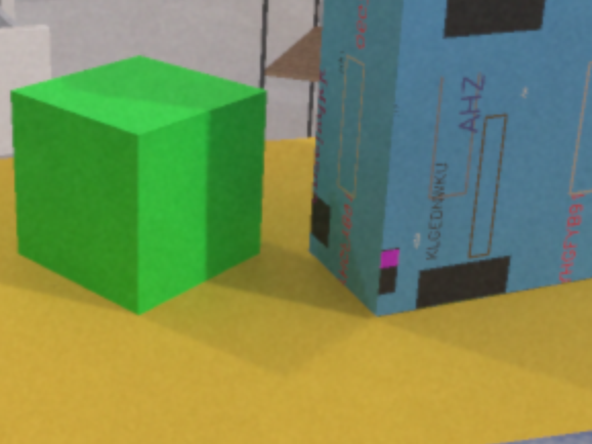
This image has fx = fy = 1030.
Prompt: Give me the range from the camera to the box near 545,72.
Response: 0.176 m

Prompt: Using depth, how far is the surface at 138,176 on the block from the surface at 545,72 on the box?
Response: 0.072 m

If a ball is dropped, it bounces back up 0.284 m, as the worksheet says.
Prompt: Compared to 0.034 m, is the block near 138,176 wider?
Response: Yes

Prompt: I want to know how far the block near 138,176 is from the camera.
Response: 0.173 m

